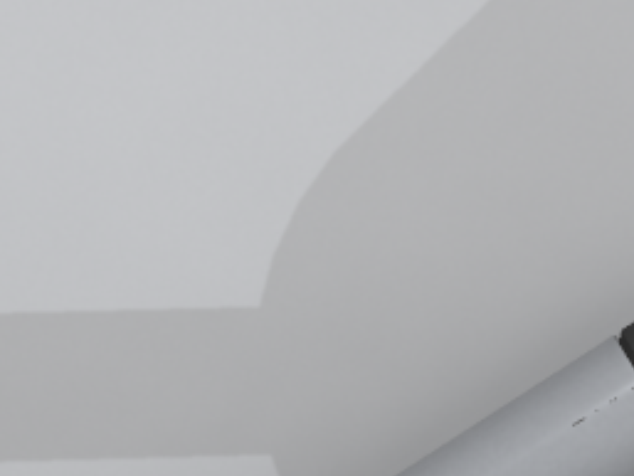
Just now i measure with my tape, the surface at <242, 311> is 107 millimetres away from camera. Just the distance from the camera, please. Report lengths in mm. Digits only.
107
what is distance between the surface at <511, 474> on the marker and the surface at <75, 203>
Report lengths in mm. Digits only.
44
